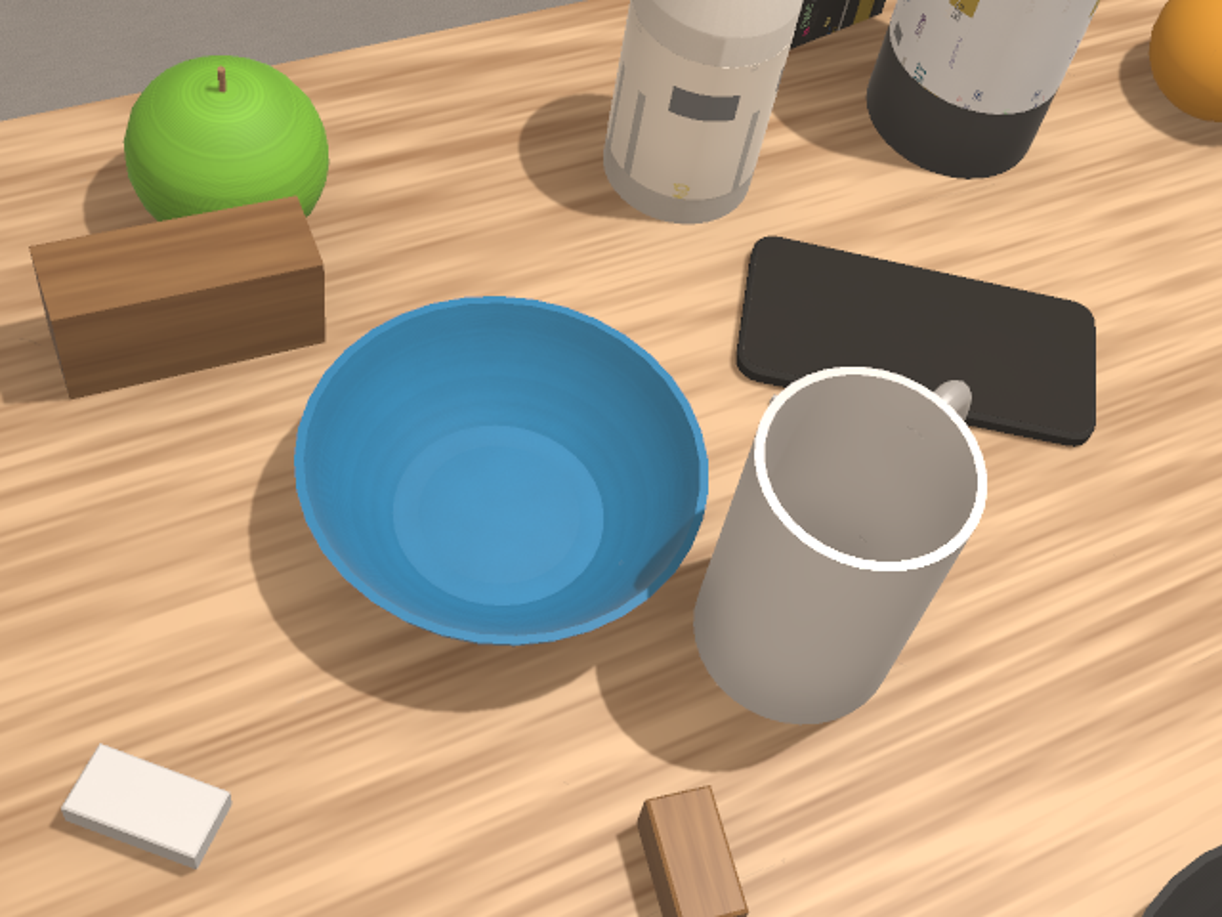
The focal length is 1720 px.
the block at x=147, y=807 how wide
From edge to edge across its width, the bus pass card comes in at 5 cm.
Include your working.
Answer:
Depth ≈ 50.6 cm
Edges: (132, 843), (161, 766)
Apparent size = √((161 − 132)² + (843 − 766)²) = 82 px
Physical size = depth × apparent size ÷ focal length = 50.6 × 82 ÷ 1720 = 2.4 cm
